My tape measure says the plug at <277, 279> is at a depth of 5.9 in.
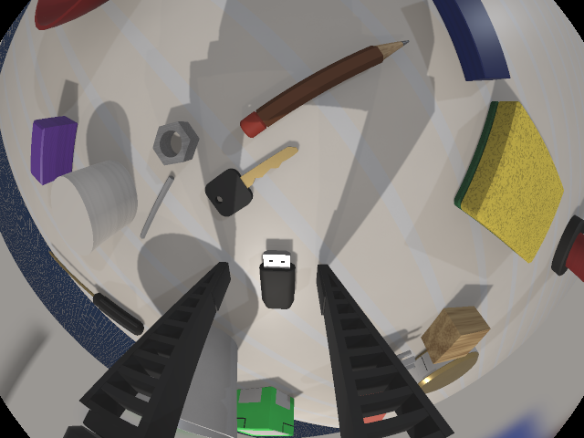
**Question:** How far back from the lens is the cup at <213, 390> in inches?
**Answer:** 5 in

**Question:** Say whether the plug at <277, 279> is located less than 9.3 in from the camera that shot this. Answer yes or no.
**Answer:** yes

